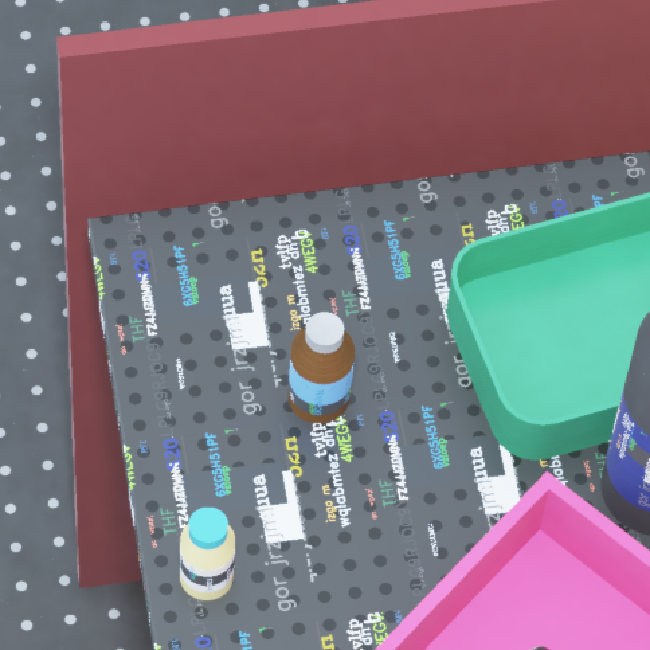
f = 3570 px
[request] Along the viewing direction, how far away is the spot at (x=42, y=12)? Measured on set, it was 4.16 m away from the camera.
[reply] Using the given value, 4.16 m.
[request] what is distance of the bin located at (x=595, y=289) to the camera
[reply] Depth: 2.97 m.
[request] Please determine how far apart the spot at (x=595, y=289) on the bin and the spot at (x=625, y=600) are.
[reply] 0.28 m
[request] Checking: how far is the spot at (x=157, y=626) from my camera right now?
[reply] 2.8 m from the camera.
